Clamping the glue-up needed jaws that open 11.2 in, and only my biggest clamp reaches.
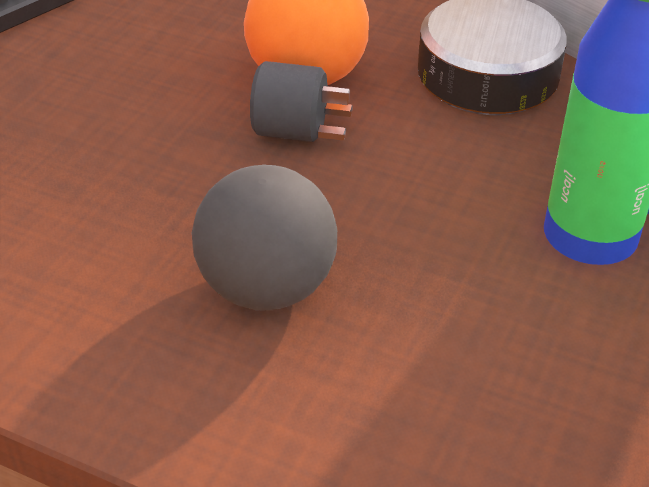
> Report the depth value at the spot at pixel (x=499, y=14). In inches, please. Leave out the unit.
24.5
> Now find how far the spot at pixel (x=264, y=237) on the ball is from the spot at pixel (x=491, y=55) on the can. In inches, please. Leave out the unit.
8.4
